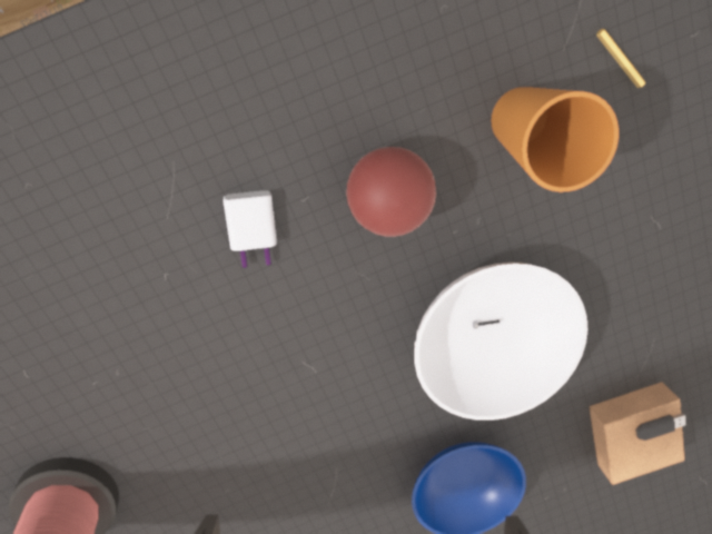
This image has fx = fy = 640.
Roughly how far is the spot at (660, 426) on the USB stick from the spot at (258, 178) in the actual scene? ~44 centimetres
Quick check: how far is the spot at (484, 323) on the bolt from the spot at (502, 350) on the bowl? ~4 centimetres
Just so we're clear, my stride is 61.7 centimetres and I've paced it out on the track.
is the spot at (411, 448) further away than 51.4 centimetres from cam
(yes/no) yes
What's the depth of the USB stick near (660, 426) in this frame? ~61.1 centimetres
